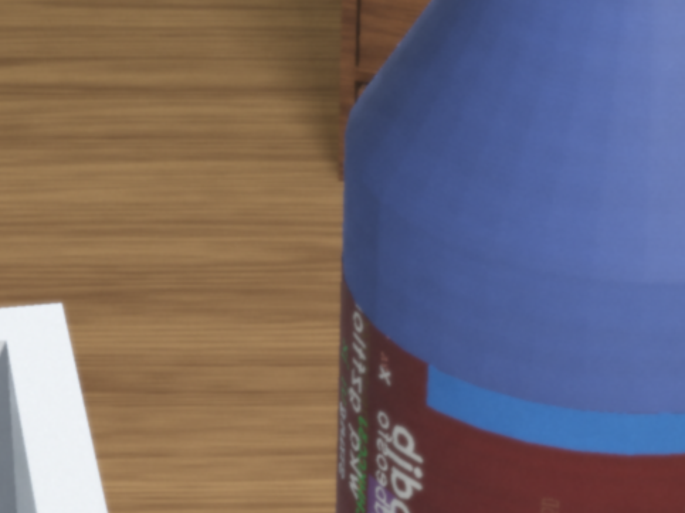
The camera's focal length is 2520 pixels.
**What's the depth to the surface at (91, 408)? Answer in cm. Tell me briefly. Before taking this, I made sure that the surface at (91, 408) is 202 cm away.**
202 cm from the camera.

